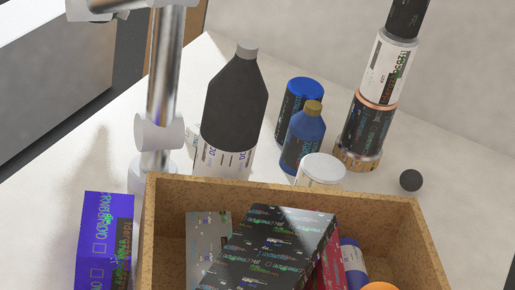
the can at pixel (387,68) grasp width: 6.4 cm
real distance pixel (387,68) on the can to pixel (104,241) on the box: 53.4 cm
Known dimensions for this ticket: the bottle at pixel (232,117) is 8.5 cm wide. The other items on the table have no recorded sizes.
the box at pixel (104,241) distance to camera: 99.6 cm
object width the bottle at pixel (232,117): 8.5 cm
